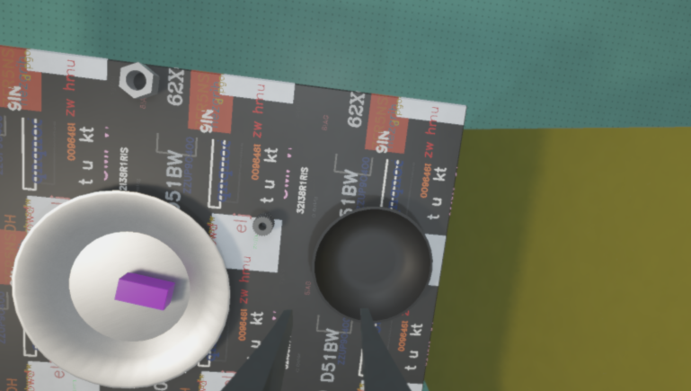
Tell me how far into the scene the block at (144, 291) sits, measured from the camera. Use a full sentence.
Relative to the camera, the block at (144, 291) sits at a depth of 17.3 in.

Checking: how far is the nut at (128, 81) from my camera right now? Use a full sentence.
The z-distance from the camera to the nut at (128, 81) is 16.4 in.

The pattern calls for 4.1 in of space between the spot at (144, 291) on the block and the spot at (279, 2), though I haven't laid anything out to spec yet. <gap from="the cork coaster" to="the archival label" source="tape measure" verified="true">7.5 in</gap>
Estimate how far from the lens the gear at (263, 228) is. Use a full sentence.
The depth of the gear at (263, 228) is 17.7 in.

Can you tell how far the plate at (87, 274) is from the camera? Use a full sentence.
The distance between the lens and the plate at (87, 274) is 17.9 in.

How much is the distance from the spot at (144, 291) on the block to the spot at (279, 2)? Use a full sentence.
The direct distance between the spot at (144, 291) on the block and the spot at (279, 2) works out to 39.5 in.

